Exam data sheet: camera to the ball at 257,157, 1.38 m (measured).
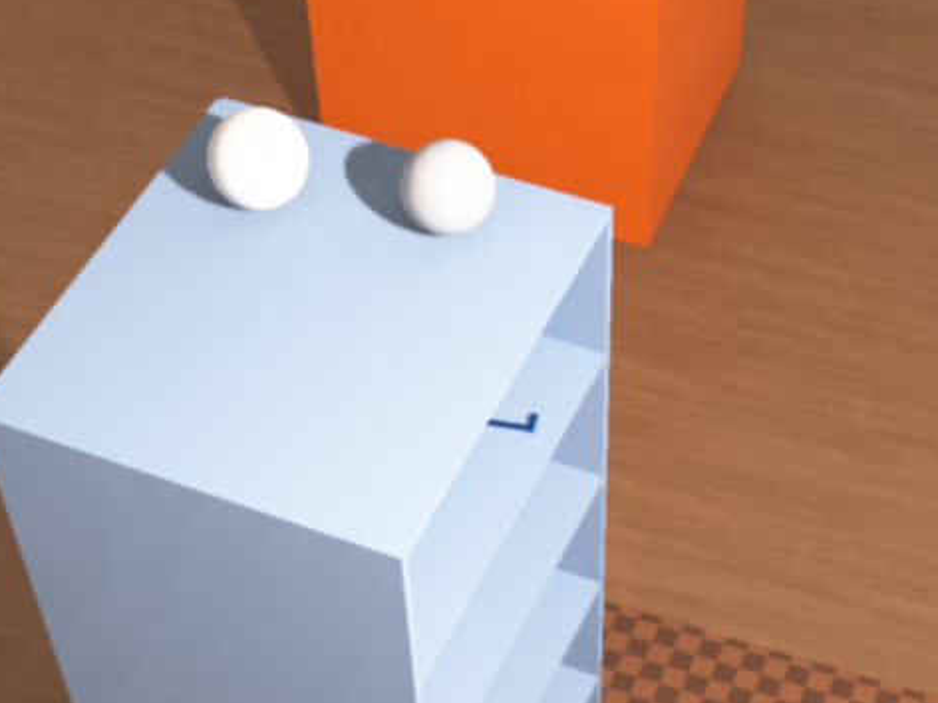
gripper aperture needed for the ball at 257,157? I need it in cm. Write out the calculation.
Depth ≈ 138.0 cm, as given
Edges: (214, 137), (301, 180)
Apparent size = sqrt((301 - 214)^2 + (180 - 137)^2) = 97 px
Focal length ≈ 2100 px
Physical size = depth * apparent size / focal length = 138.0 * 97 / 2100 = 6.4 cm
